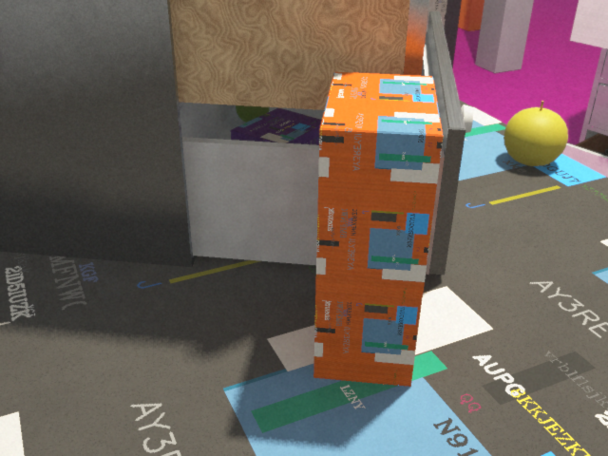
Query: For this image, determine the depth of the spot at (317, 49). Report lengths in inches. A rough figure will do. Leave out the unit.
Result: 17
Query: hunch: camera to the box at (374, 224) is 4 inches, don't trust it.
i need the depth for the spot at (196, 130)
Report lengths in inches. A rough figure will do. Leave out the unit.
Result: 26
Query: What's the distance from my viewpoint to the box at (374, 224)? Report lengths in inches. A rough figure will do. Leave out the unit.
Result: 14
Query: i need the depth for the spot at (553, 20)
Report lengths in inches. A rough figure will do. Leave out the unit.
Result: 152
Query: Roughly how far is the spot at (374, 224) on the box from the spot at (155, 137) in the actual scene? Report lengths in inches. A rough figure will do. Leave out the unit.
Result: 8
